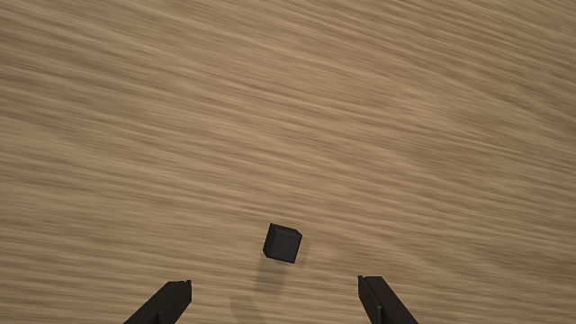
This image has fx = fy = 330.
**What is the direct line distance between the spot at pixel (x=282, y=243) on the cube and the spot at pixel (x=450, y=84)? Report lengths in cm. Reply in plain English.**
Taking depth into account, the spot at pixel (x=282, y=243) on the cube and the spot at pixel (x=450, y=84) are 16.3cm apart.

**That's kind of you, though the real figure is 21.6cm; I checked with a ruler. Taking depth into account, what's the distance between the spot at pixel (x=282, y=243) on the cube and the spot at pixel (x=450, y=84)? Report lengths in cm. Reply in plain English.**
The spot at pixel (x=282, y=243) on the cube and the spot at pixel (x=450, y=84) are 21.6cm apart.

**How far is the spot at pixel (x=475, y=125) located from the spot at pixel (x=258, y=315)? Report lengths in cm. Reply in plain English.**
Straight-line distance, the spot at pixel (x=475, y=125) to the spot at pixel (x=258, y=315): 26.7cm.

